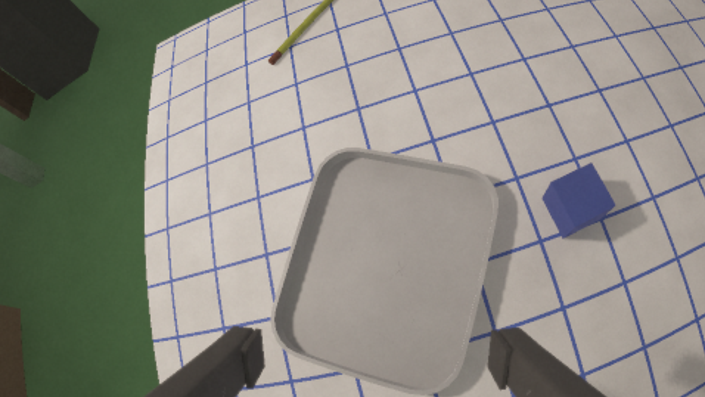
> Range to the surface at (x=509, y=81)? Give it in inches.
10.8 in
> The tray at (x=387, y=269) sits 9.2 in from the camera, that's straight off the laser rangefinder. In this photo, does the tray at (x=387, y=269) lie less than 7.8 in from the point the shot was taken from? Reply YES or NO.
NO
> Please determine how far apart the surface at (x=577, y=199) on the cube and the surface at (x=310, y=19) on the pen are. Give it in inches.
10.1 in
